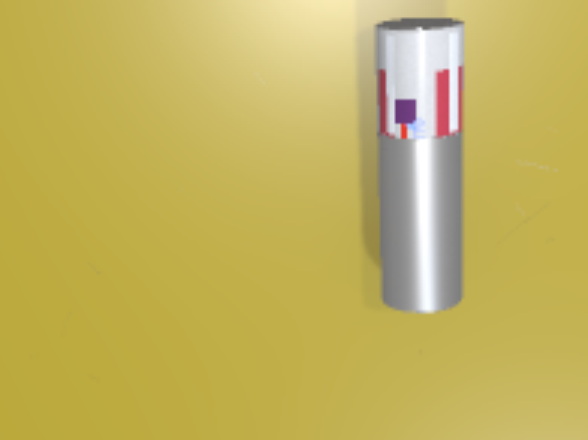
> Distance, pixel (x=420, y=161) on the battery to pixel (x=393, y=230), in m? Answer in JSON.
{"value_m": 0.019}
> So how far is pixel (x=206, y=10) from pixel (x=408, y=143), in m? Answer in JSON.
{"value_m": 0.06}
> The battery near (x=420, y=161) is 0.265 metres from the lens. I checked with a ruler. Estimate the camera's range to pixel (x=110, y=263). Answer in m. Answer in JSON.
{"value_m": 0.296}
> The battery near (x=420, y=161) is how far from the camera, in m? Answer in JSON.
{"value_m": 0.265}
